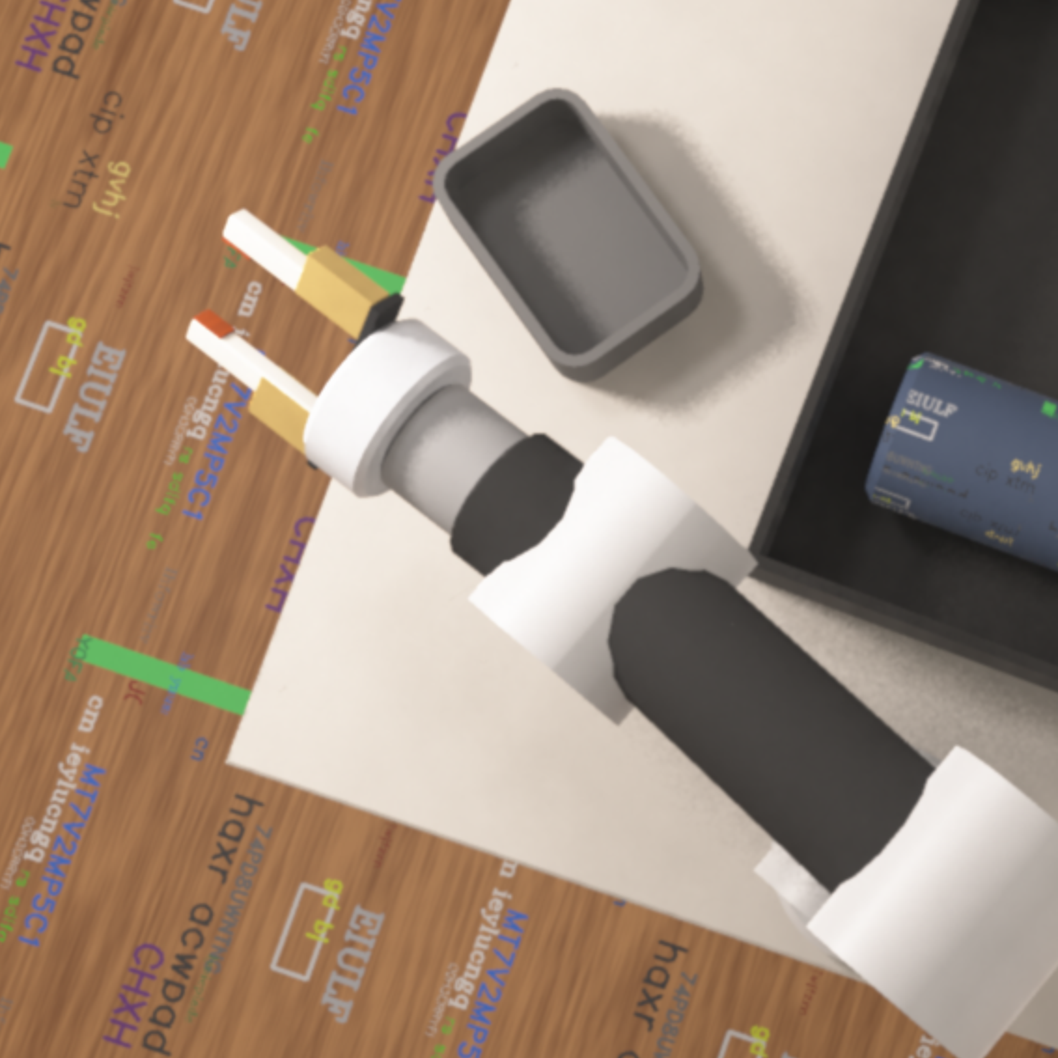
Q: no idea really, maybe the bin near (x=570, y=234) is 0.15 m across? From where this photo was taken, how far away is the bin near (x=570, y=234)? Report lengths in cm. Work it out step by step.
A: Physical size ~ 10.4 cm
Endpoints: (496, 287), (643, 181)
Size in the image = sqrt((643 - 496)**2 + (287 - 181)**2) = 181 px
Focal length ~ 2910 px
Depth = focal length * physical size / size in the image = 2910 * 10.4 / 181 = 167.2 cm
